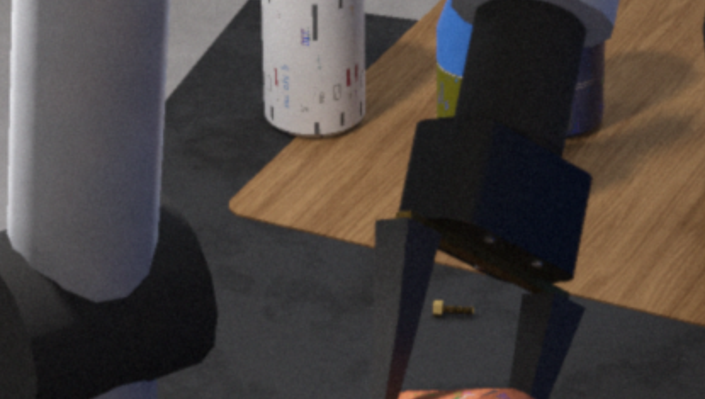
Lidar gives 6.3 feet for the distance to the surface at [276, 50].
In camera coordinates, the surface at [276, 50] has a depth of 6.3 feet.
